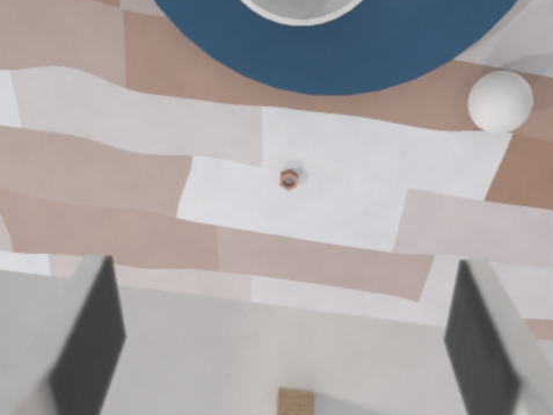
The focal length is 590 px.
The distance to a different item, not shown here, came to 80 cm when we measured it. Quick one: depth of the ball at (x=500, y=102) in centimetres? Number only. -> 36.5
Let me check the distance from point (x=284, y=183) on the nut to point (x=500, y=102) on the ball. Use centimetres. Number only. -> 15.7
